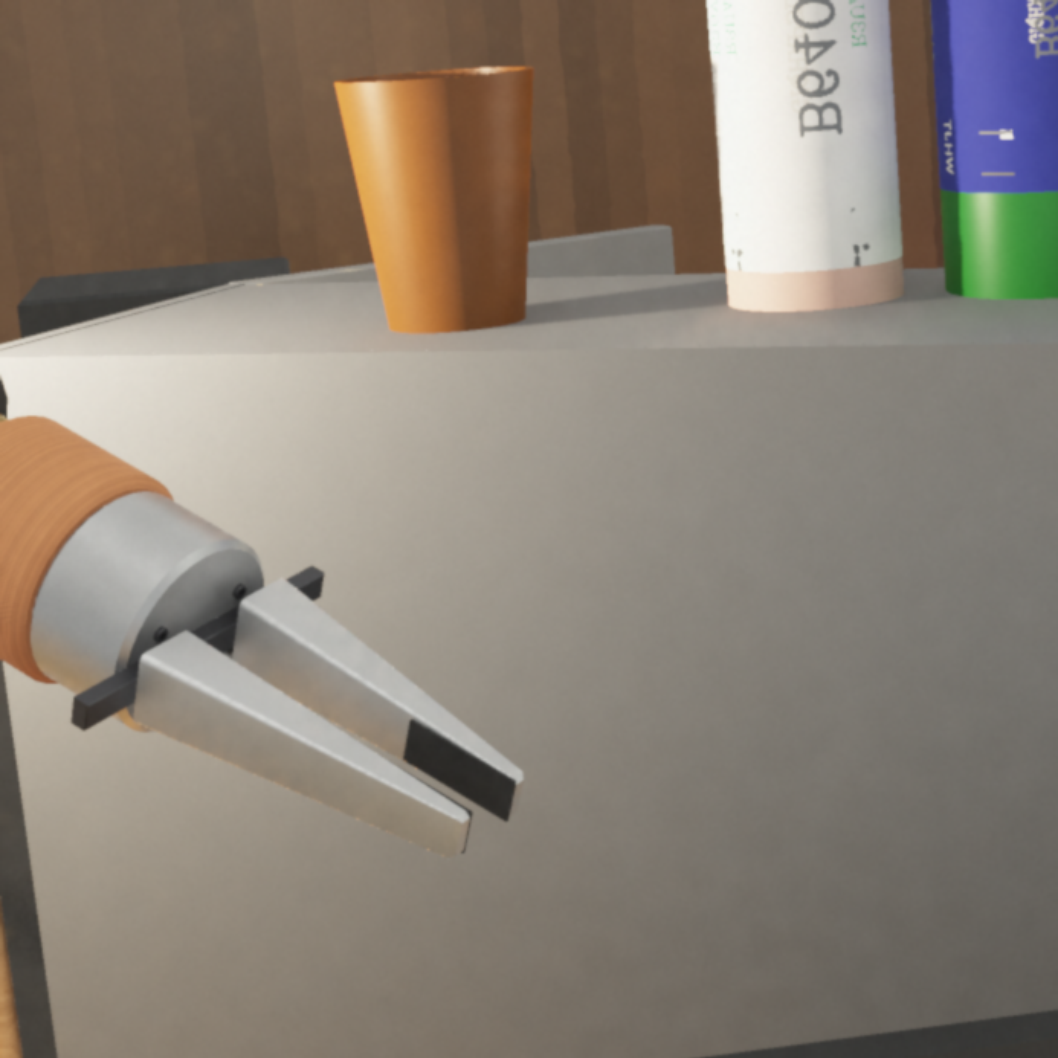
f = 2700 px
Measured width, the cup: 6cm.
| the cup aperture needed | 6cm |
